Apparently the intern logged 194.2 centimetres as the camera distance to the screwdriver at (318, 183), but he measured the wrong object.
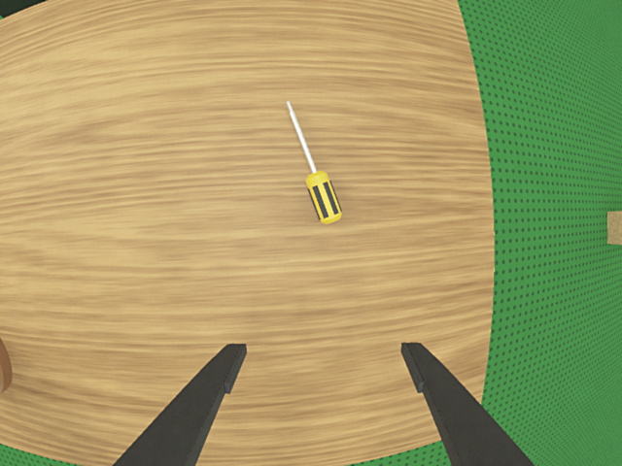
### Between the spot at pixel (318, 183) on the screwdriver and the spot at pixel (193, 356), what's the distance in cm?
Somewhere around 18 centimetres.

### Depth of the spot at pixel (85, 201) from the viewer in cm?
Close to 22.7 centimetres.

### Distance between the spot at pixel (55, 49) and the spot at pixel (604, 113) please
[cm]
257.4 centimetres or so.

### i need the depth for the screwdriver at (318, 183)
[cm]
Approximately 24.3 centimetres.

